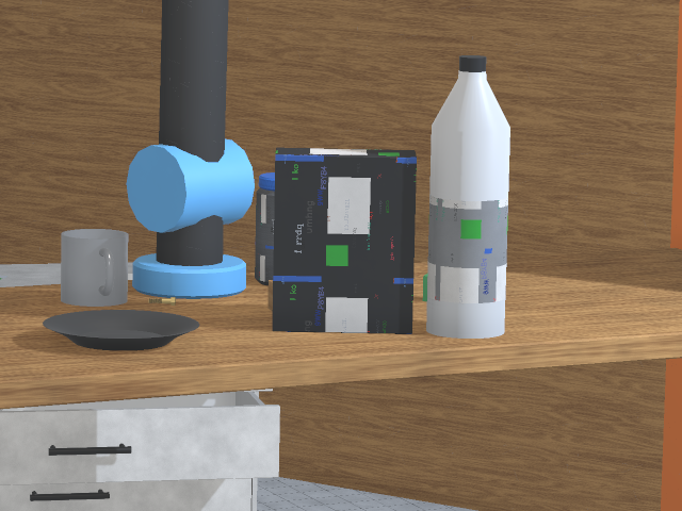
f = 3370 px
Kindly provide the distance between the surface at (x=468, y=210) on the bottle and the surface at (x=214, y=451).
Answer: 5.2 ft
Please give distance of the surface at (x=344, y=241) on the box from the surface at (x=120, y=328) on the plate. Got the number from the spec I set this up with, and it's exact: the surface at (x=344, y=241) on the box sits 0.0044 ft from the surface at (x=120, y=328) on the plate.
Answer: Roughly 0.9 ft. The 0.0044 ft figure must have the wrong number or unit.
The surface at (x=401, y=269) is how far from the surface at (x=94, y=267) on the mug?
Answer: 1.2 ft
